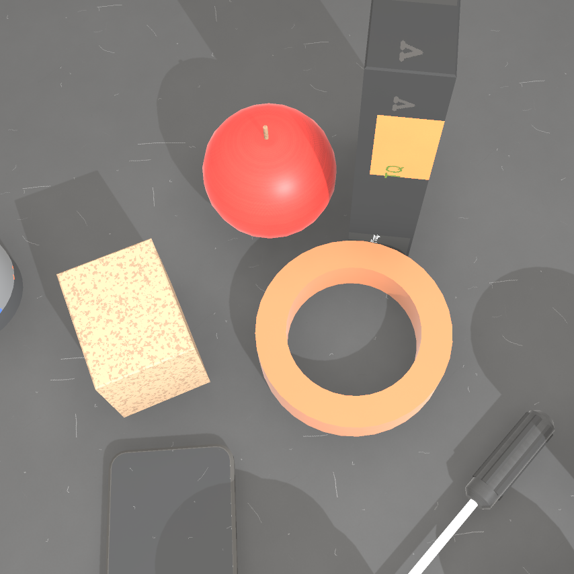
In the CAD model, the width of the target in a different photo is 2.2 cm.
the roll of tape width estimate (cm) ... 10.9
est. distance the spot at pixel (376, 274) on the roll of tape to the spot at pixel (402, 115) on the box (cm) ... 13.4
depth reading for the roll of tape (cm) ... 45.5
